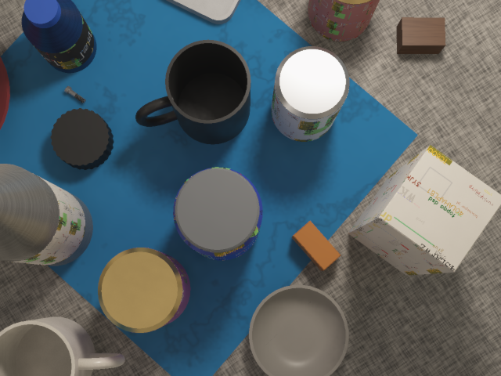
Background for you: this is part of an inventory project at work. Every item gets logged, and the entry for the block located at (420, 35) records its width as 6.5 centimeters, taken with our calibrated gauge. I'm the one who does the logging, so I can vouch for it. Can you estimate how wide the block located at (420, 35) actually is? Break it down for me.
Physical size ≈ 6.5 cm (your figure)
There's nothing to calculate: the width is 6.5 cm.
